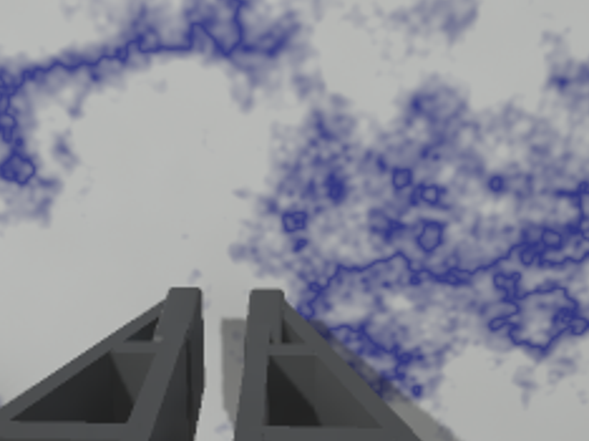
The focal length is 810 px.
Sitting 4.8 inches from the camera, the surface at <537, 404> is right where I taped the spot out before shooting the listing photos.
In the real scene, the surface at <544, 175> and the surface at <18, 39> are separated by 2.8 inches, point to point.
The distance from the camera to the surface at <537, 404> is 4.8 inches.
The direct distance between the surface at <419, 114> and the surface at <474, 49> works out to 0.4 inches.
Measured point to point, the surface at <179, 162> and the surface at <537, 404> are 2.5 inches apart.
